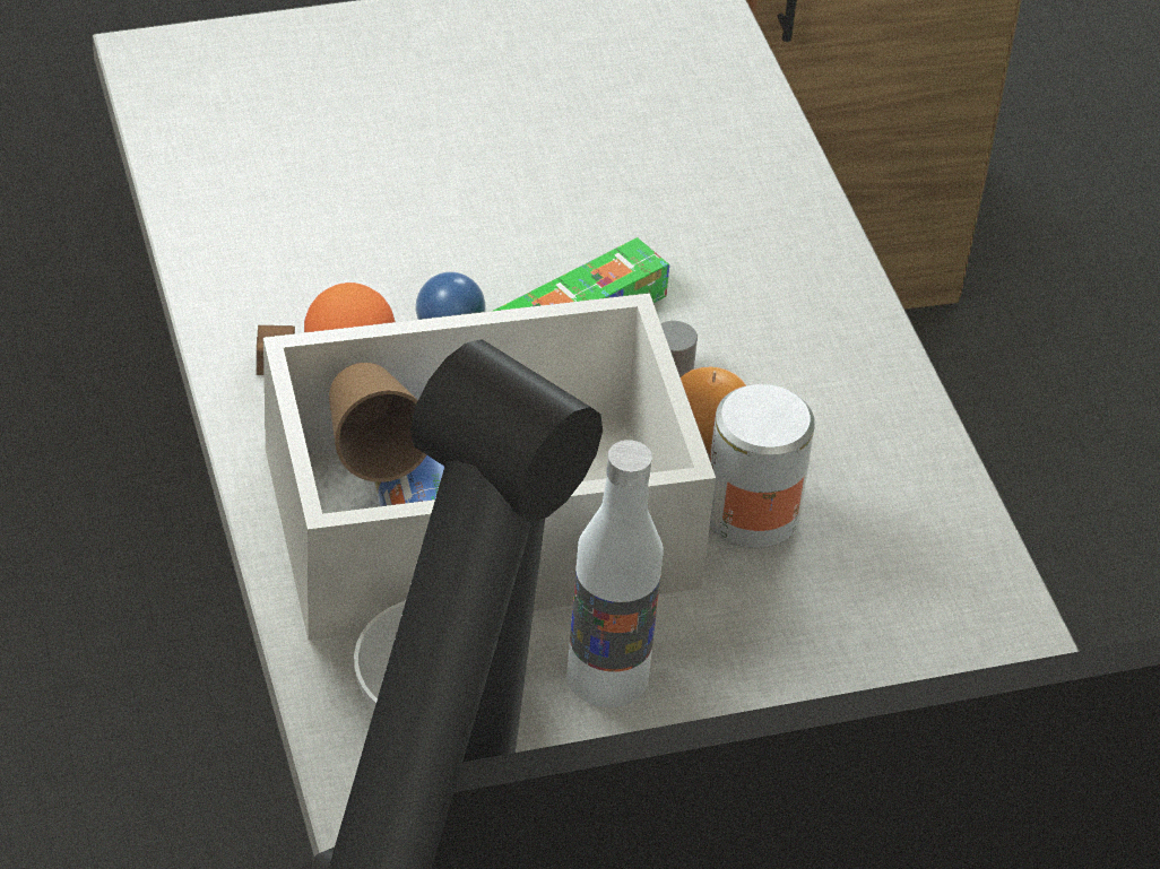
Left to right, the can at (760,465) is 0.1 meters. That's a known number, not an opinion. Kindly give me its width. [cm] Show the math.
Real size ≈ 10.0 cm (from the question)
Answer: 10.0 cm
